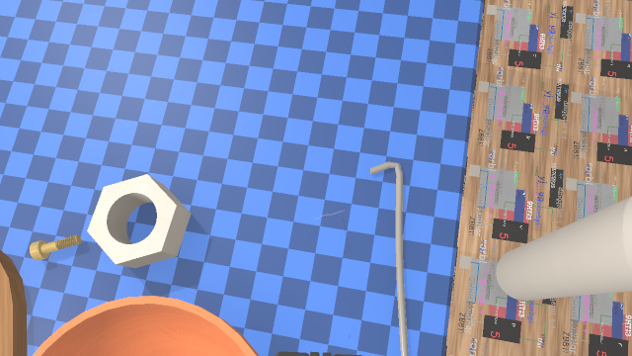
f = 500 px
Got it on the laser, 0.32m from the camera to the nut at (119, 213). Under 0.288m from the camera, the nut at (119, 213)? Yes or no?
no
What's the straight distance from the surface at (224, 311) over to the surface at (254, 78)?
0.158m
